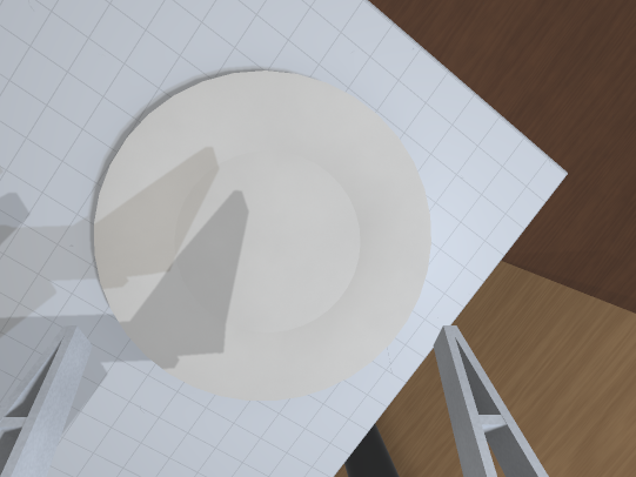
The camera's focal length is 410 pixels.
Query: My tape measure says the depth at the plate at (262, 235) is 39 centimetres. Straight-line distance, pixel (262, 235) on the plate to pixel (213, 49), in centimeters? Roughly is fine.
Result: Roughly 17 centimetres
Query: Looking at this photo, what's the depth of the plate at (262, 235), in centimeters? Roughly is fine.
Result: 39 centimetres
